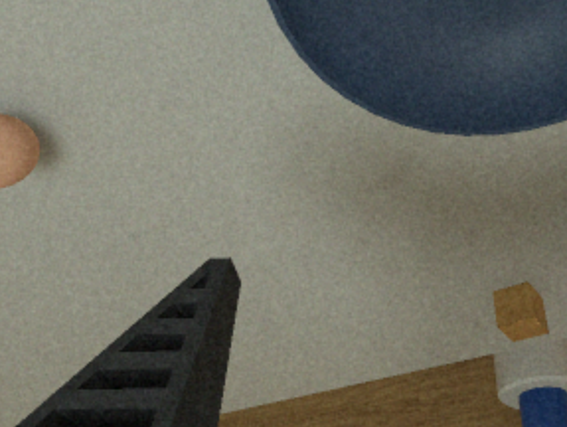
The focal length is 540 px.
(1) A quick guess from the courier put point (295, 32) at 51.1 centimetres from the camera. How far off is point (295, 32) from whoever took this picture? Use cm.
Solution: 20.6 cm
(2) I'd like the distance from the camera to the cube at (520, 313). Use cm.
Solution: 39.6 cm
